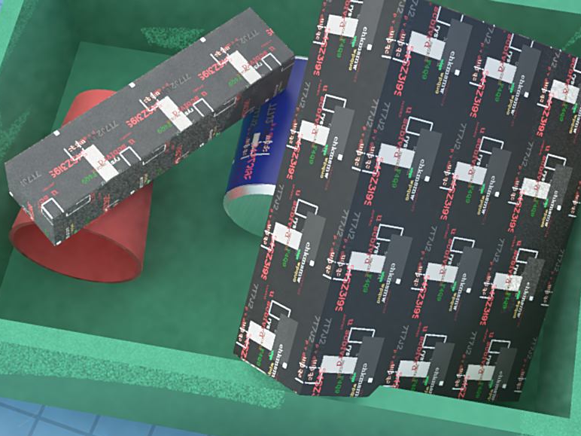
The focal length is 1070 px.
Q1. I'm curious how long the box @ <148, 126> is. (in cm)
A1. 19.5

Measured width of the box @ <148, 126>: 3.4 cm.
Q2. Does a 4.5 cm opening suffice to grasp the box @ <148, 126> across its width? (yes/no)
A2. yes

